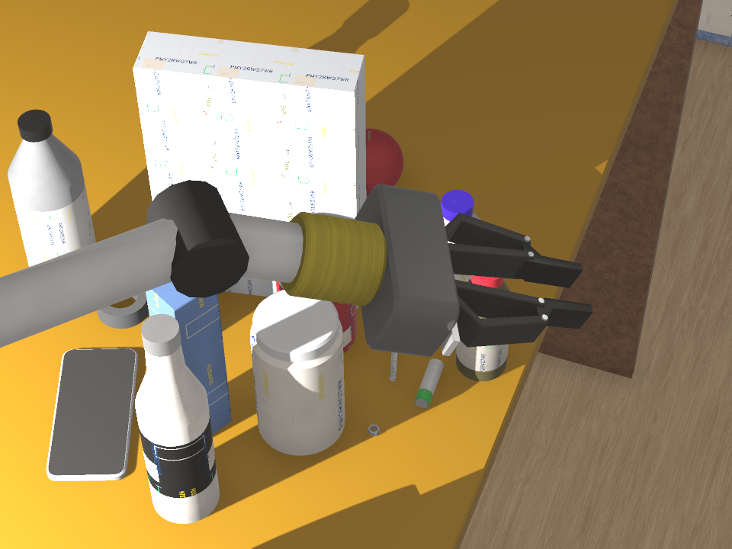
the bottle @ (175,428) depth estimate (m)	1.33
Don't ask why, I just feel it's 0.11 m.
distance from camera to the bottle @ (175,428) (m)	1.33
